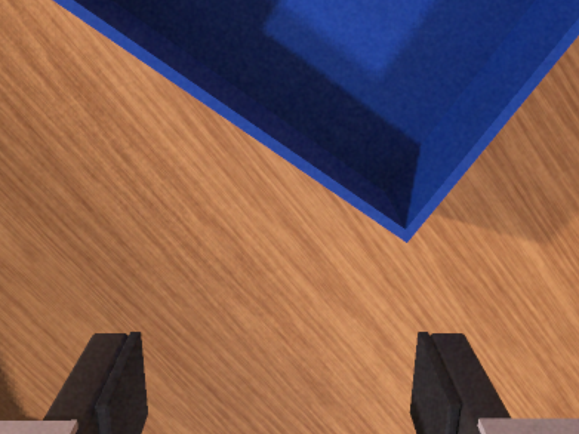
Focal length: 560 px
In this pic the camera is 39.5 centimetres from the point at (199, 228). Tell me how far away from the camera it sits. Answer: 39.5 centimetres
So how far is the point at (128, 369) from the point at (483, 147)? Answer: about 22.2 centimetres
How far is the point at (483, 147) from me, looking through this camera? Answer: about 29.6 centimetres
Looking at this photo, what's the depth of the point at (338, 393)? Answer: about 44 centimetres
